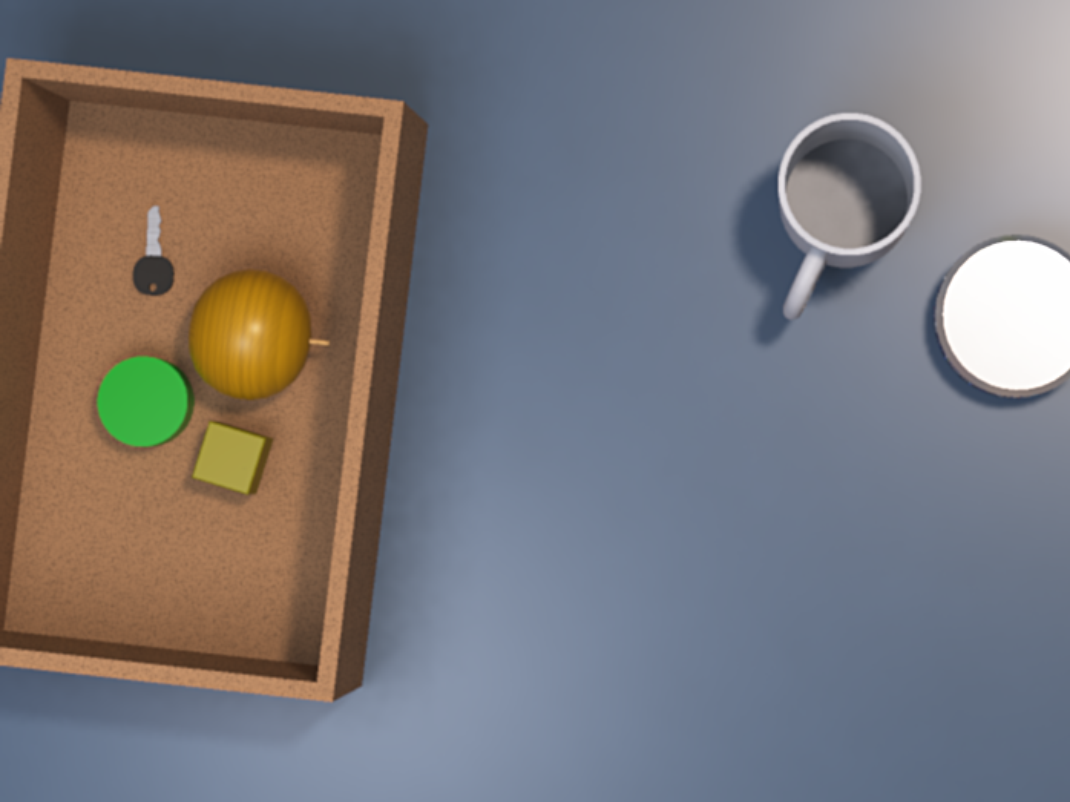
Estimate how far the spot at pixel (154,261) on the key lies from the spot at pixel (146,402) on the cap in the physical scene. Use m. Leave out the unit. 0.08
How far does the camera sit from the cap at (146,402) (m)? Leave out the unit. 1.83
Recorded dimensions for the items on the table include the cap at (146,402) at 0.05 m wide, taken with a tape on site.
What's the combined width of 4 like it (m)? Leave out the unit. 0.2
